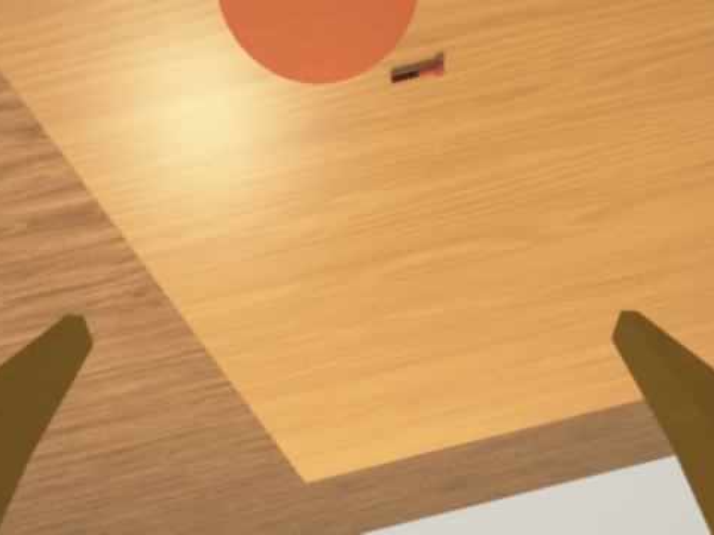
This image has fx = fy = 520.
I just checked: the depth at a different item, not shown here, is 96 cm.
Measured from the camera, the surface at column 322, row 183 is 32 cm away.
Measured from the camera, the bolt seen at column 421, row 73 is 27 cm away.
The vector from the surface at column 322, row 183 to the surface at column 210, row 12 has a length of 11 cm.
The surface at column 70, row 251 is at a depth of 141 cm.
